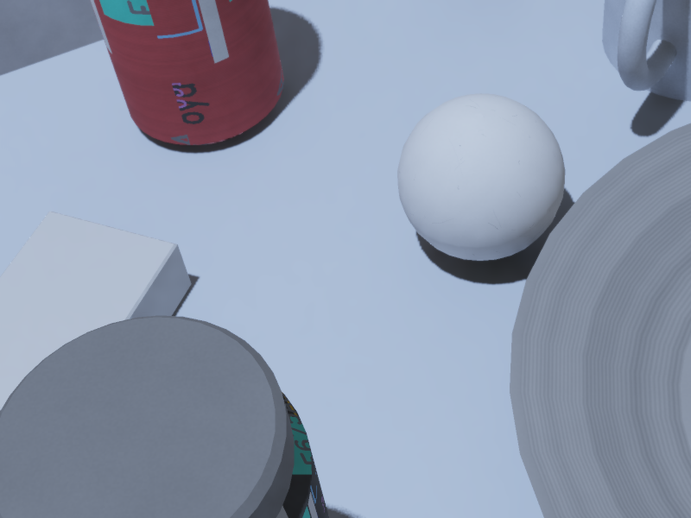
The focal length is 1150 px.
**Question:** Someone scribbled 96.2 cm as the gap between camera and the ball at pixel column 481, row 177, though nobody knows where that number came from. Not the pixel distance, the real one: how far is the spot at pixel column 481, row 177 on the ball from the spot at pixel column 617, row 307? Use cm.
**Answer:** 6.1 cm

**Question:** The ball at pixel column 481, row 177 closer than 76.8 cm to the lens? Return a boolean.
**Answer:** true

